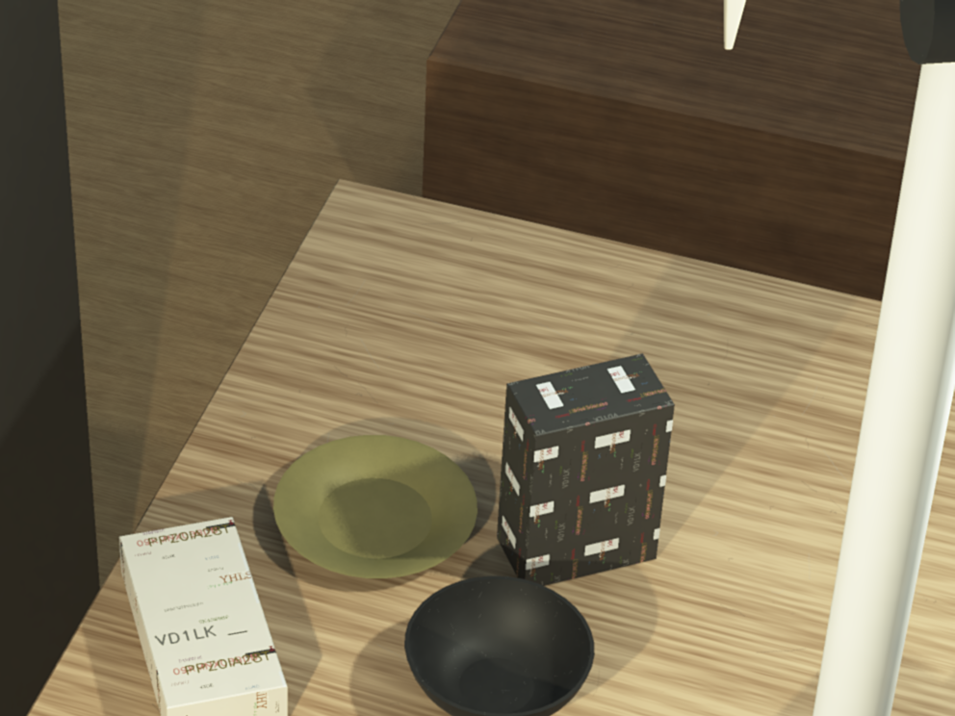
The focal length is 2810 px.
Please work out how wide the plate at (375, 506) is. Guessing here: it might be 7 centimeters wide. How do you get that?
Depth ≈ 211.5 cm
Endpoints: (273, 506), (477, 506)
Apparent span = 477 - 273 = 204 px
True span = depth · apparent span / focal length = 211.5 · 204 / 2810 = 15.4 cm
